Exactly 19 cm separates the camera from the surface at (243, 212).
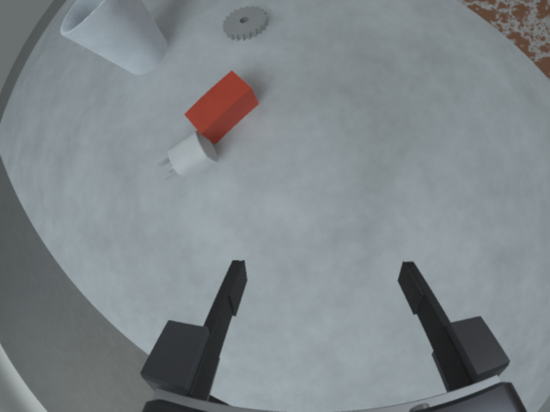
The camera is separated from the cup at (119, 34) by 13.8 cm.
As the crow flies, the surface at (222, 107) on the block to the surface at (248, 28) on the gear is 9.9 cm.
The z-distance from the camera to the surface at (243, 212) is 19 cm.
